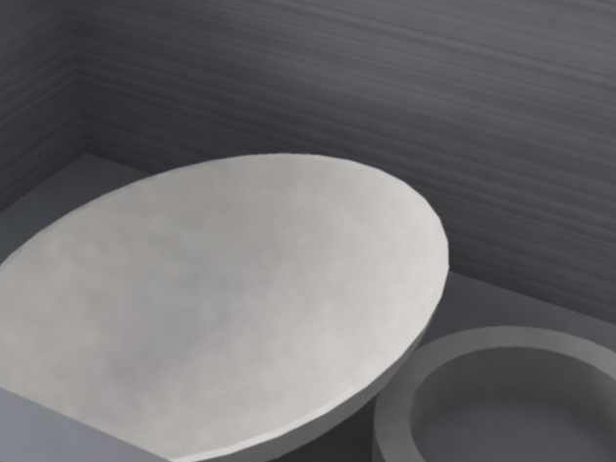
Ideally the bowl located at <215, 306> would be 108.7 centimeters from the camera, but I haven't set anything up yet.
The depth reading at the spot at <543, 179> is 45.7 centimeters.
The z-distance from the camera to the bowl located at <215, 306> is 46.6 centimeters.
